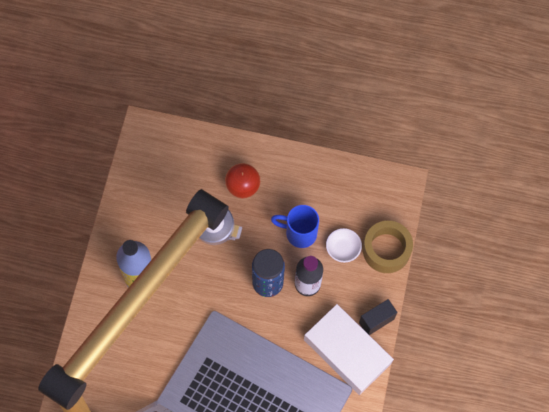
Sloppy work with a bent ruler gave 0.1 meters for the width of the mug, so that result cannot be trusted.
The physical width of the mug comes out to 0.08 meters.
